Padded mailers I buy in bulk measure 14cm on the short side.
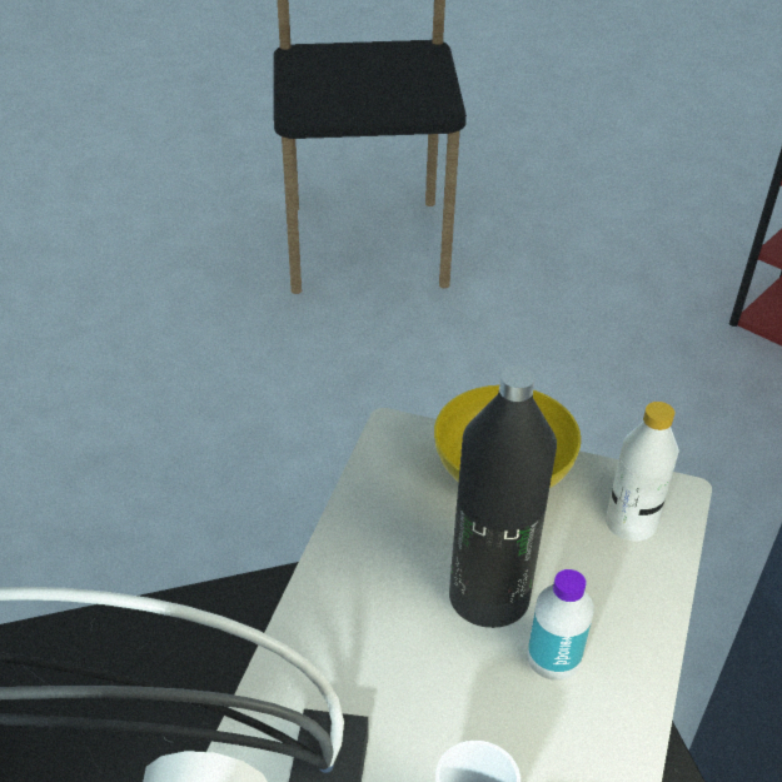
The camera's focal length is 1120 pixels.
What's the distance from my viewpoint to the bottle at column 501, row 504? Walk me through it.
True size: about 8.4 cm
Opposite edges: (459, 489), (546, 504)
Size in the image = sqrt((546 - 459)^2 + (504 - 489)^2) = 88 px
Distance from the camera = focal length * true size / size in the image = 1120 * 8.4 / 88 = 106.9 cm
